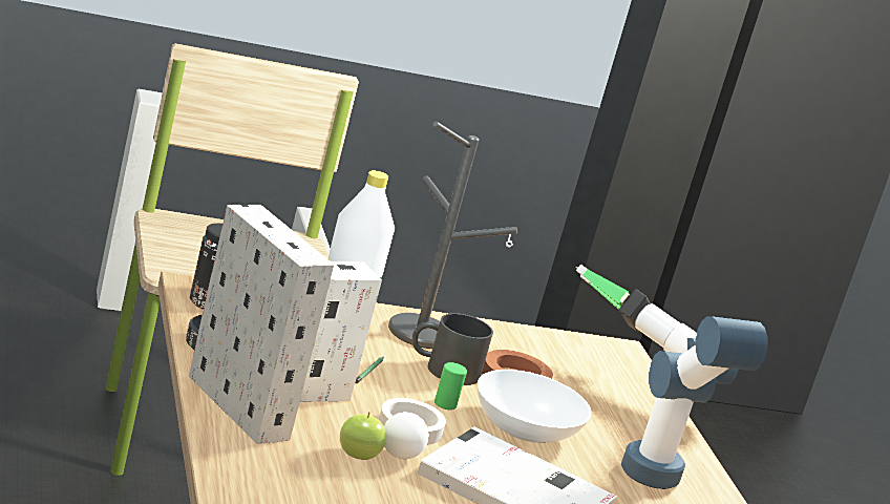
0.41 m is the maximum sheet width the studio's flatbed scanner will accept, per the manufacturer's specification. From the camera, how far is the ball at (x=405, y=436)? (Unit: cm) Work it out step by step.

Real size ~ 5.8 cm
Edges: (386, 435), (427, 435)
Size in the image = 427 - 386 = 41 px
Focal length ~ 1820 px
Depth = focal length * real size / size in the image = 1820 * 5.8 / 41 = 257.5 cm
